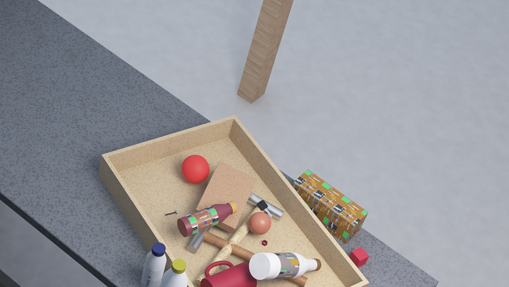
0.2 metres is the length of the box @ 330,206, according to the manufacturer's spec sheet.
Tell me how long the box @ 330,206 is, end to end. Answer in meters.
0.2 metres.

